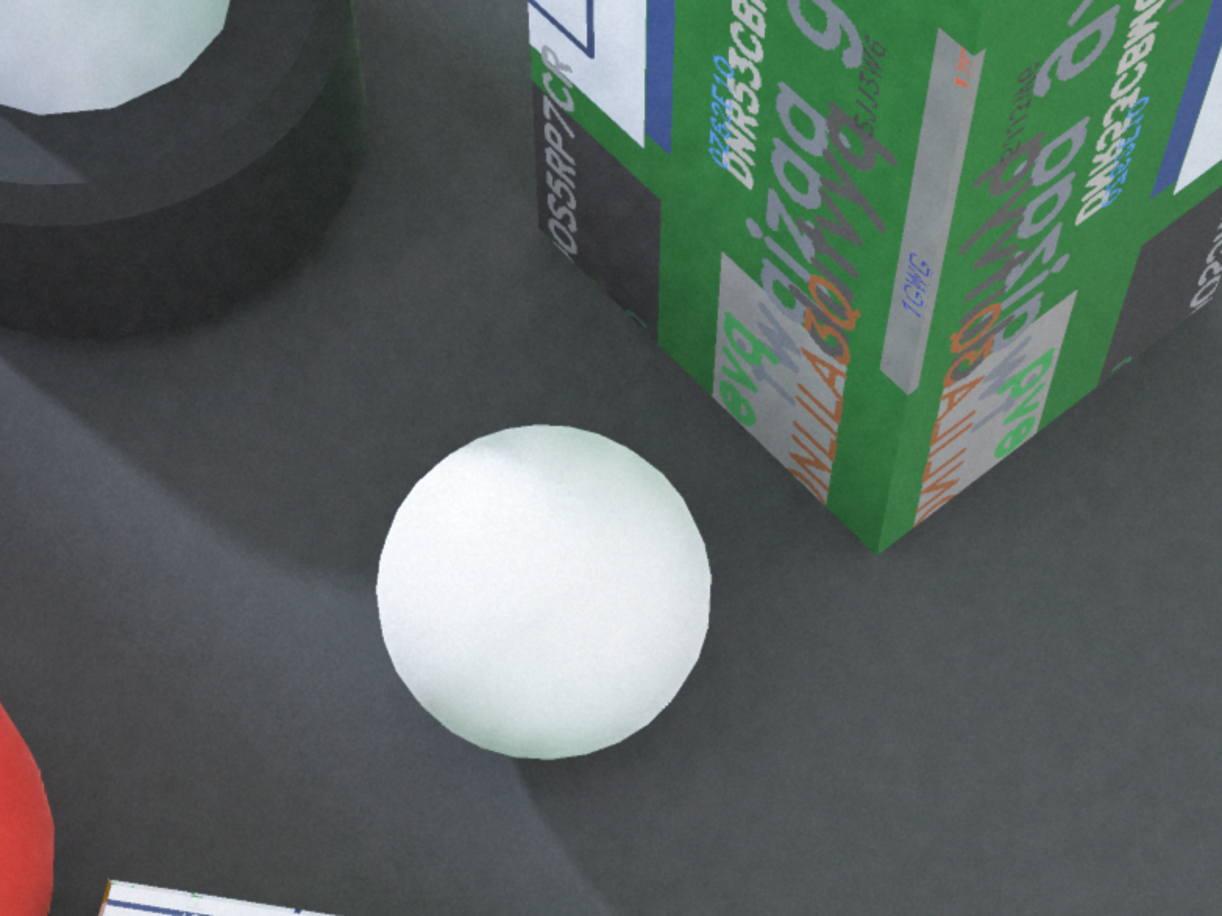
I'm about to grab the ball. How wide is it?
Something like 4.2 cm.
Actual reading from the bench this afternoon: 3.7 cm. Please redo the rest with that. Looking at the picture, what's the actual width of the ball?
According to the information above, 3.7 cm.
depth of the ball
25.3 cm.
